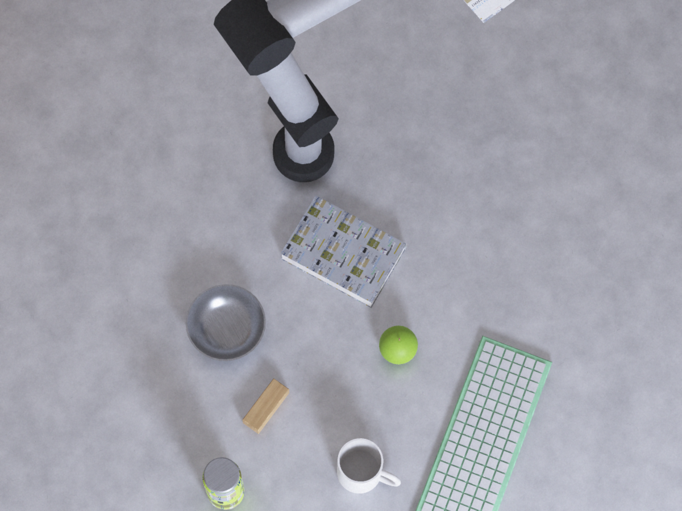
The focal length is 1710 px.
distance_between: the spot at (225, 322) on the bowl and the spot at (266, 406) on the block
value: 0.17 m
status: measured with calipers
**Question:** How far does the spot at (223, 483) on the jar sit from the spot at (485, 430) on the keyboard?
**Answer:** Straight line: 0.46 m.

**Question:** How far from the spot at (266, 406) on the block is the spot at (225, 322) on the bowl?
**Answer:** 0.17 m

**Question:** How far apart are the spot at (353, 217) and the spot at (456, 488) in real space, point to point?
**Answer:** Straight line: 0.5 m.

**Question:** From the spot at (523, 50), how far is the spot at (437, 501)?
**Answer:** I get 0.85 m.

